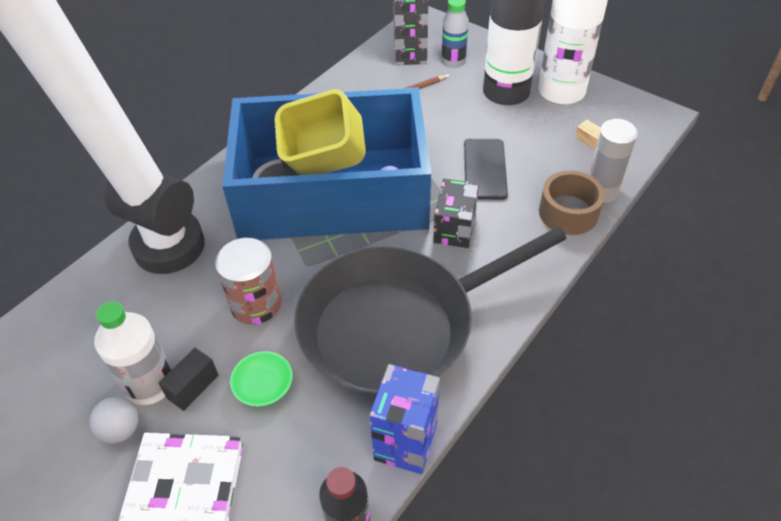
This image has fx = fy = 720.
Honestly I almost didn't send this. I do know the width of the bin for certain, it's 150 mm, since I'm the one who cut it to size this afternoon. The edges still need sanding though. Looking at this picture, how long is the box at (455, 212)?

116 mm

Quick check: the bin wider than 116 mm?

yes

